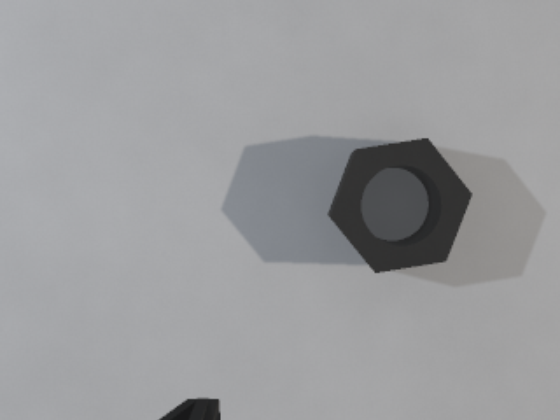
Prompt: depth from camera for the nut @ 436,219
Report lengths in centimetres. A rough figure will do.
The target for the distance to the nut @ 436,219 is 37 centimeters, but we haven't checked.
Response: 20 centimeters or so.

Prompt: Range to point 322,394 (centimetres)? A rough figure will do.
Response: Roughly 22 centimeters from the viewpoint.

